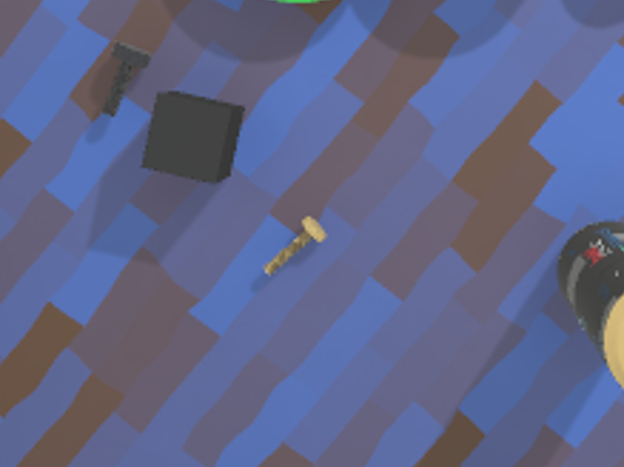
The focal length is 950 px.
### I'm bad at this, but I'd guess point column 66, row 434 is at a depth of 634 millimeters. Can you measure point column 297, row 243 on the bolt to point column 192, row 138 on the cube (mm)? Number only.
79

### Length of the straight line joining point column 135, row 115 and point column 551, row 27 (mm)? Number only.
222

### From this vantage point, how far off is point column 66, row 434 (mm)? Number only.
539

